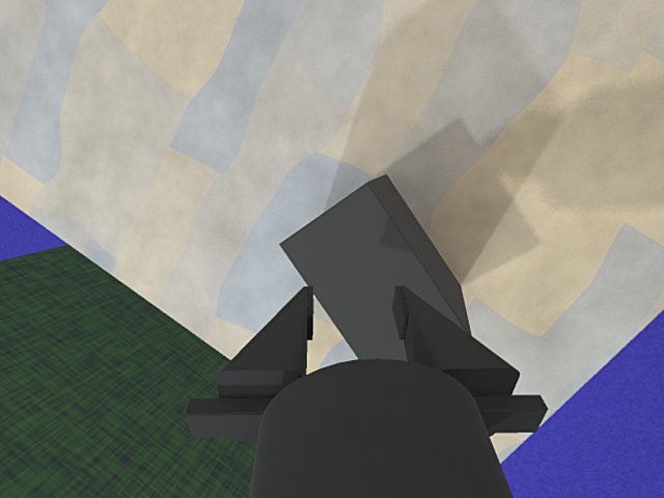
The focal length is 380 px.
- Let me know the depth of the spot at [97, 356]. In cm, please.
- Approximately 67.6 centimeters
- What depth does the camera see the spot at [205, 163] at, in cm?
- Approximately 32.1 centimeters
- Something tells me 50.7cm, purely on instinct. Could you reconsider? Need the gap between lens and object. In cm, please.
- Approximately 32.1 centimeters
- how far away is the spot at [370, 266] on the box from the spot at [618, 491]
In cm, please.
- Approximately 162.6 centimeters
